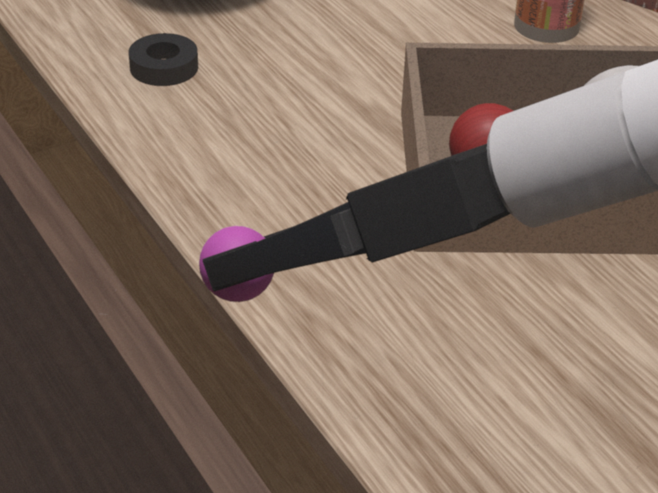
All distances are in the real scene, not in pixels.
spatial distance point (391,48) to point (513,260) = 13.2 inches
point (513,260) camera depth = 41.8 inches
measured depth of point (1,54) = 86.5 inches
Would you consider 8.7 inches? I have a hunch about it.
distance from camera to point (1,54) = 86.5 inches
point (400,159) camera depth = 45.8 inches
